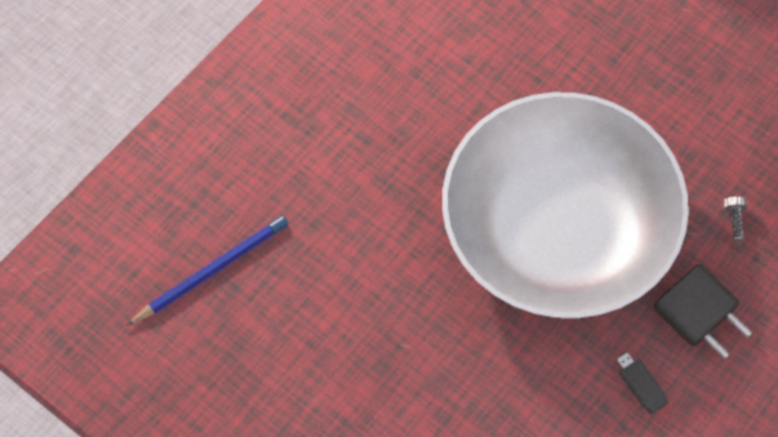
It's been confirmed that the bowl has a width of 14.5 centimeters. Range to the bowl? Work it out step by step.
Real size = 14.5 cm (given)
Endpoints: (443, 204), (687, 204)
Size in the image = 687 − 443 = 244 px
Focal length ≈ 1480 px
Distance from the camera = focal length × real size ÷ size in the image = 1480 × 14.5 ÷ 244 = 88.0 cm
